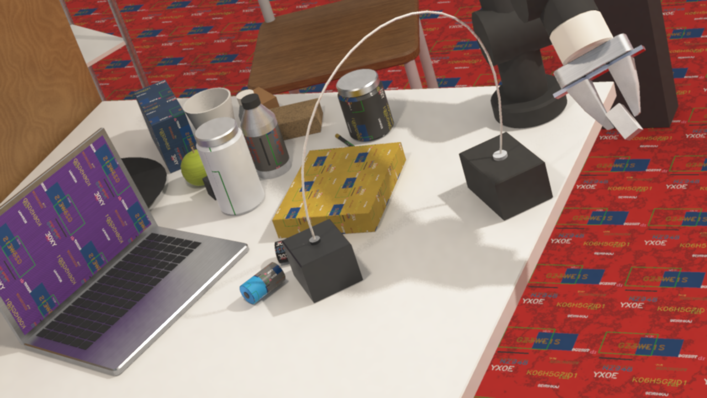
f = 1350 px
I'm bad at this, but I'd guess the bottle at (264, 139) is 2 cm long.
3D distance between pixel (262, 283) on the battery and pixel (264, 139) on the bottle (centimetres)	34
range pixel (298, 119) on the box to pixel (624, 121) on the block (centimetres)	76
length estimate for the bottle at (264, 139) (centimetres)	15
